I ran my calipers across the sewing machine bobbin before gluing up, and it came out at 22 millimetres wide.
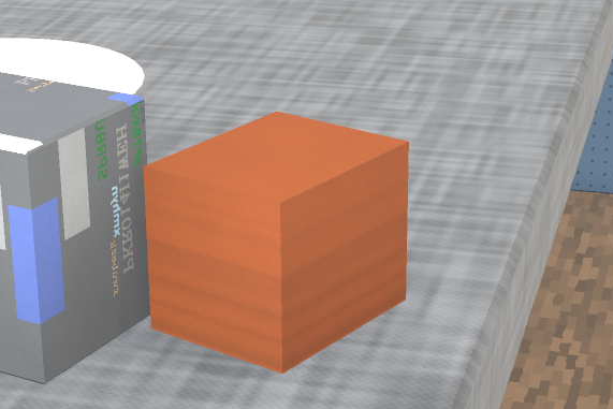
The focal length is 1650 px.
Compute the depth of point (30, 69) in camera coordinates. ~463 millimetres
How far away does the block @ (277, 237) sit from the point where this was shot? ~307 millimetres
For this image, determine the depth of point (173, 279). ~328 millimetres
